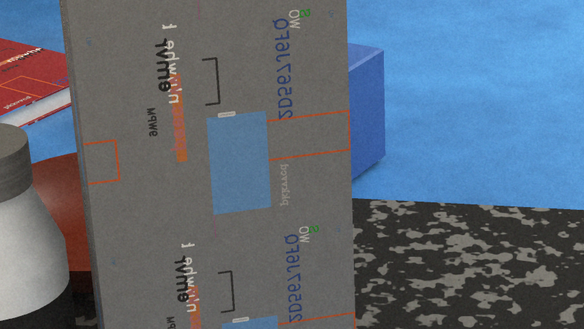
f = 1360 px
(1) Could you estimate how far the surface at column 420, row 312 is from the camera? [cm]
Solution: 50.9 centimetres
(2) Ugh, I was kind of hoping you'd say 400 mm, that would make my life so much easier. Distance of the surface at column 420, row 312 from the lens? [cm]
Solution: 50.9 centimetres
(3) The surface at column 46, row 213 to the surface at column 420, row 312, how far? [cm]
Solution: 16.9 centimetres
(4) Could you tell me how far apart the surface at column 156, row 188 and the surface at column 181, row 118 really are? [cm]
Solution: 2.1 centimetres
